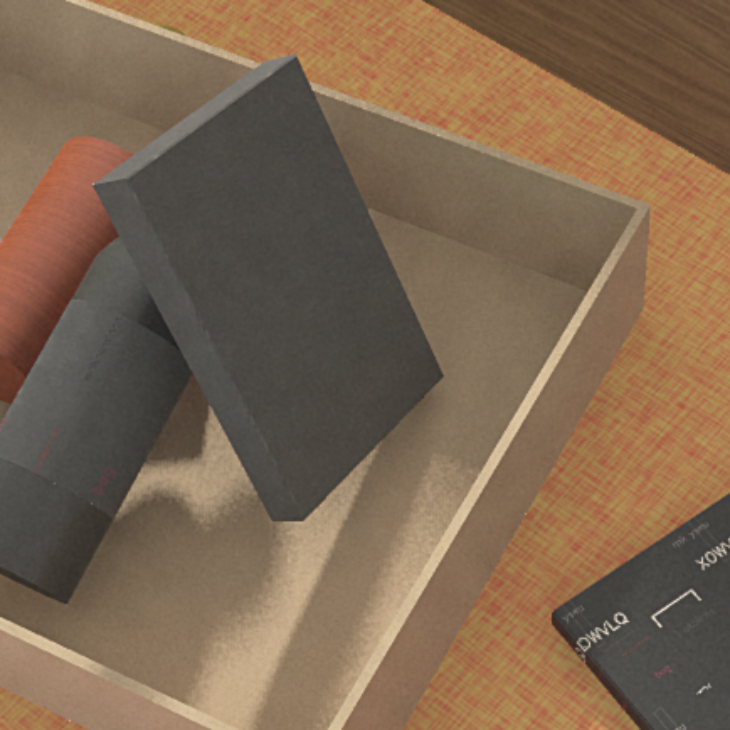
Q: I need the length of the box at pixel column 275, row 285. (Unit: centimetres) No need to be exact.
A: 16cm
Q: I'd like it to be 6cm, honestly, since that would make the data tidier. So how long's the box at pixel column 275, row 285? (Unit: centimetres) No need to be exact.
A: 16cm
